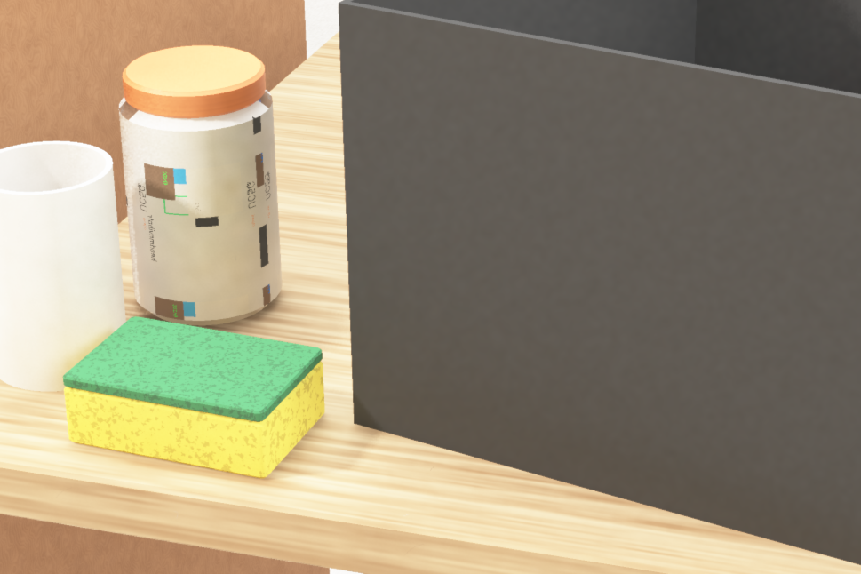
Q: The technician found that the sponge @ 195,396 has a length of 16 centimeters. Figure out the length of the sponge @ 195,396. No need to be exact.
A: 16 centimeters
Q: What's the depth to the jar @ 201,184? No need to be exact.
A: 143 centimeters
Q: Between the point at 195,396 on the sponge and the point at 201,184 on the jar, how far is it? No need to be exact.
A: 19 centimeters
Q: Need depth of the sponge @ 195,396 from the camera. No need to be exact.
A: 129 centimeters
